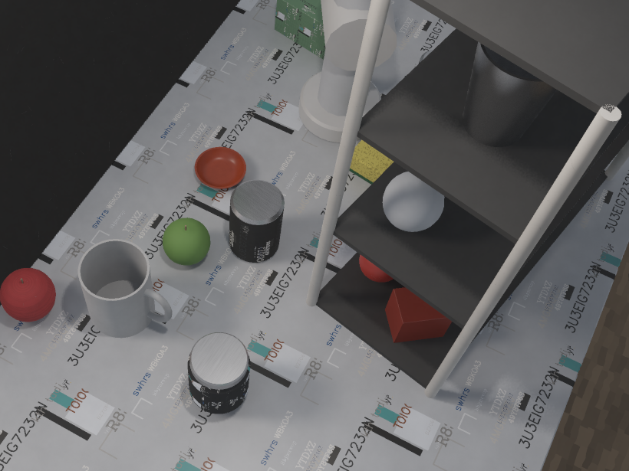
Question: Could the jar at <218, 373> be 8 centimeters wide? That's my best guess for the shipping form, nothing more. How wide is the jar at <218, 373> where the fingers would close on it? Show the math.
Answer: Distance ≈ 101.5 cm
Opposite edges: (188, 373), (249, 373)
Size in the image = 249 - 188 = 61 px
Focal length ≈ 820 px
Actual size = distance * size in the image / focal length = 101.5 * 61 / 820 = 7.6 cm
